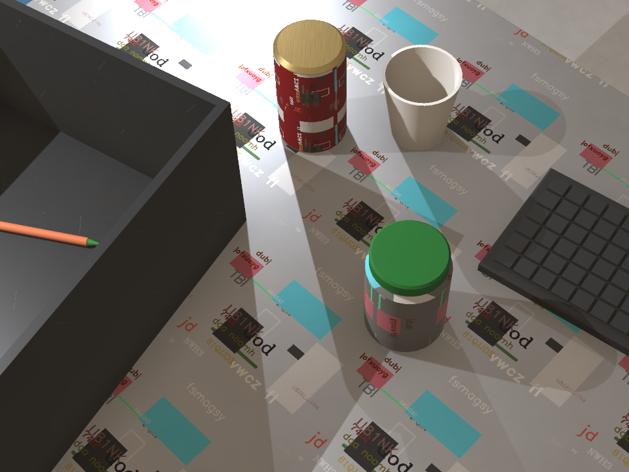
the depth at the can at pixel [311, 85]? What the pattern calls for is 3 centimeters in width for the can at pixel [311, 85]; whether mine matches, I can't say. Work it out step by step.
True size ≈ 6.4 cm
Edges: (276, 86), (346, 86)
Apparent size = 346 - 276 = 70 px
Focal length ≈ 1100 px
Depth = focal length * true size / apparent size = 1100 * 6.4 / 70 = 100.6 cm
